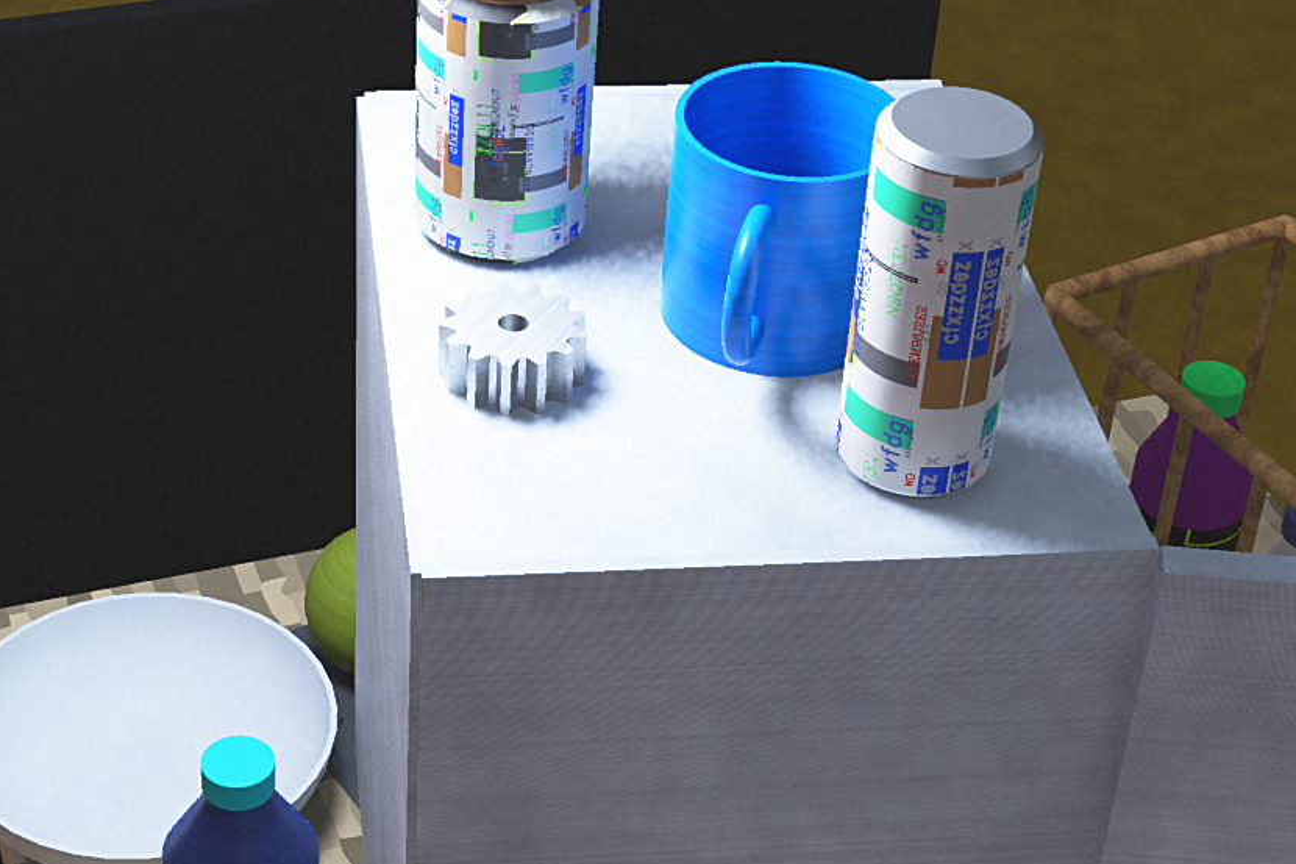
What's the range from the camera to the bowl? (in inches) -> about 52.9 inches
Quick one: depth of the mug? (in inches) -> about 36.2 inches
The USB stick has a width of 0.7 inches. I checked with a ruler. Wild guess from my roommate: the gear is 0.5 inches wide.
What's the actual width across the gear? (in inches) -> about 2 inches
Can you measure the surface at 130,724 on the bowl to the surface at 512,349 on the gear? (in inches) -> about 18.9 inches
